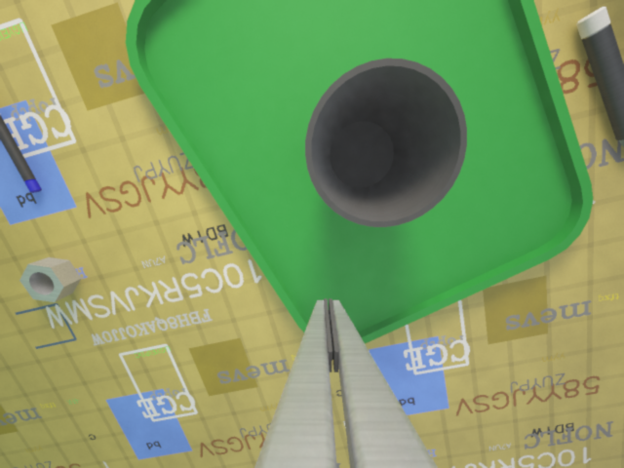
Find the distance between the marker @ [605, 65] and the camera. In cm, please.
roughly 17.1 cm
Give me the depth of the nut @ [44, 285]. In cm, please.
roughly 22.7 cm
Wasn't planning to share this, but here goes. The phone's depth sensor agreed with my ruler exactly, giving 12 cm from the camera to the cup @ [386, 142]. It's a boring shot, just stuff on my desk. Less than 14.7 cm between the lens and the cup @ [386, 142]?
yes
